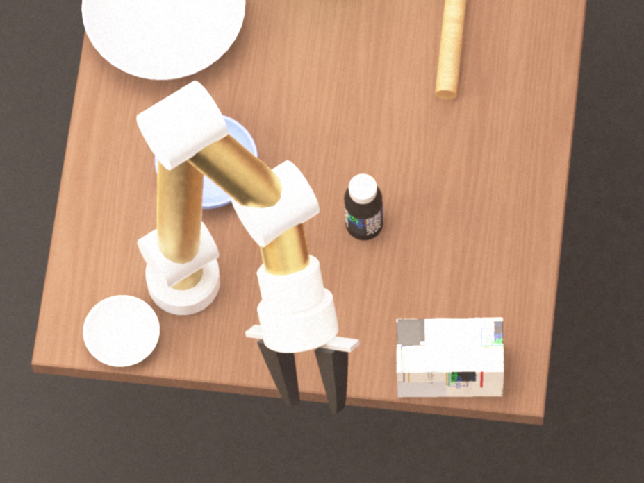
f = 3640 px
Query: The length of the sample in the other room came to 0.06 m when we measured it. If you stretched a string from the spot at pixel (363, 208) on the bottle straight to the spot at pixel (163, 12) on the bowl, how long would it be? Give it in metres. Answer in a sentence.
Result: The vector from the spot at pixel (363, 208) on the bottle to the spot at pixel (163, 12) on the bowl has a length of 0.37 m.
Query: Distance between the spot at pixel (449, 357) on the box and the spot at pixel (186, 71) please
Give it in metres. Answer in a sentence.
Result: Between the spot at pixel (449, 357) on the box and the spot at pixel (186, 71), the distance is 0.48 m.
